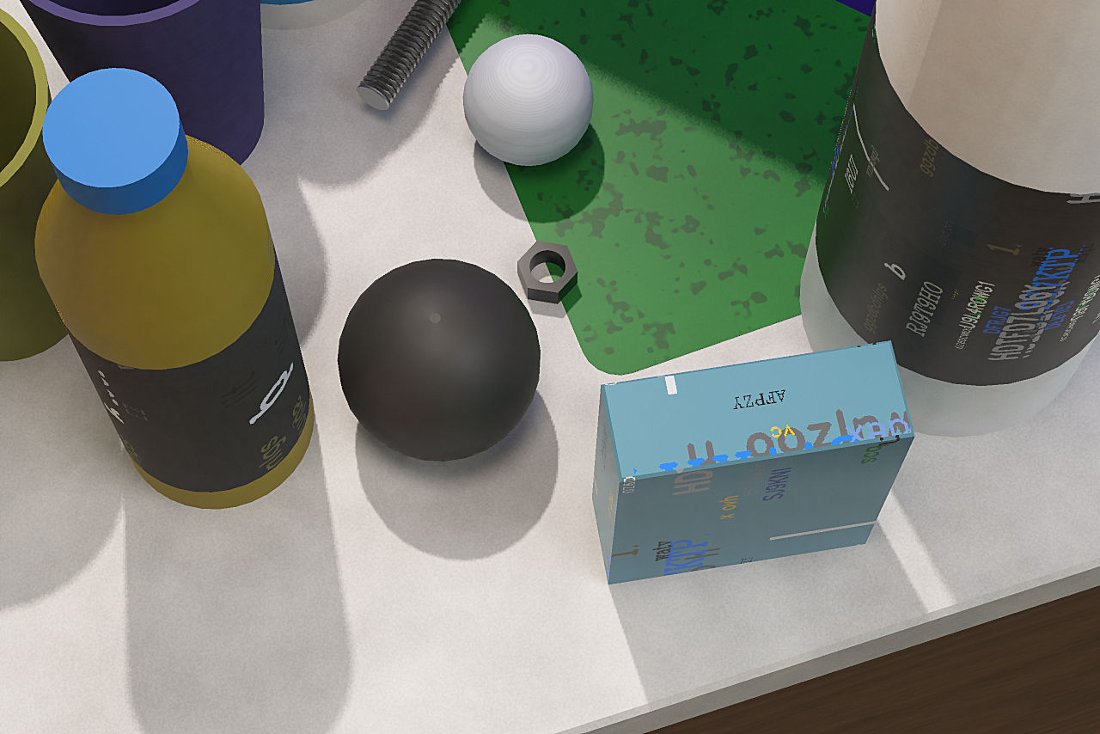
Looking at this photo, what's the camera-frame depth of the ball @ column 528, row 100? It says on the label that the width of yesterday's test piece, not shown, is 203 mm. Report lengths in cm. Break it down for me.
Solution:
True size ≈ 3.9 cm
Opposite edges: (463, 100), (592, 100)
Size in pixels = 592 - 463 = 129 px
Focal length ≈ 2130 px
Depth = focal length × true size / size in pixels = 2130 × 3.9 / 129 = 64.4 cm
